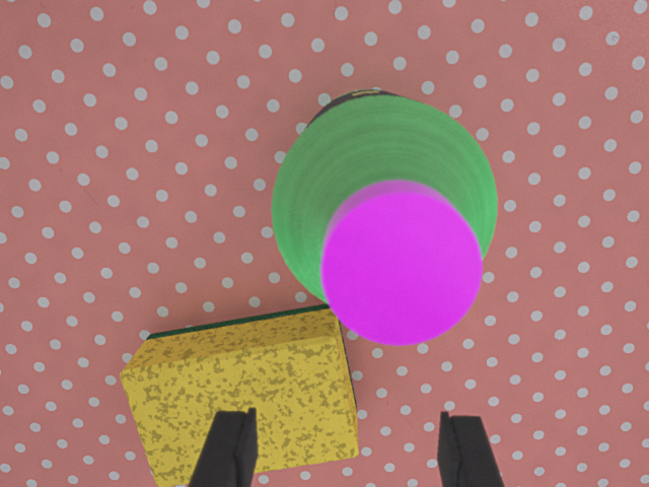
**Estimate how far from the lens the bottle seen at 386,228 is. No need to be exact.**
10 cm.

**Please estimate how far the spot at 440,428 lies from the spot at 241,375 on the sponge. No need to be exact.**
13 cm.

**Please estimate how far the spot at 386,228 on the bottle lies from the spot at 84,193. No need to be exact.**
20 cm.

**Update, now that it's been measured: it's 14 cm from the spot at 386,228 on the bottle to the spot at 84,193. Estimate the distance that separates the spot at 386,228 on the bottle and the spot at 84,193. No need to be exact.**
14 cm.

